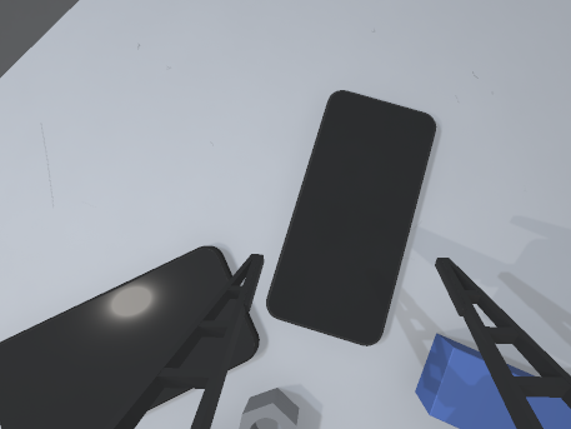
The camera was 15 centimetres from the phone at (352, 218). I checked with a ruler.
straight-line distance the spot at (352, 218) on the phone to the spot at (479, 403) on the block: 10.8 centimetres
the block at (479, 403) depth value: 11.9 centimetres
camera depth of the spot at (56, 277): 18 centimetres
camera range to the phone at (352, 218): 15 centimetres
